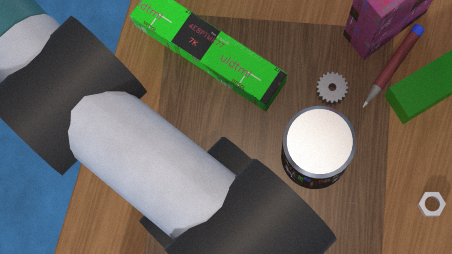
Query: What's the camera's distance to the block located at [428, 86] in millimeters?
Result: approx. 1089 millimeters
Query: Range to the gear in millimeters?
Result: approx. 1115 millimeters
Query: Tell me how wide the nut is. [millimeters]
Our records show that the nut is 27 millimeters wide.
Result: 27 millimeters
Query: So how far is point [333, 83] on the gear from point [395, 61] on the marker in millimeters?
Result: approx. 74 millimeters
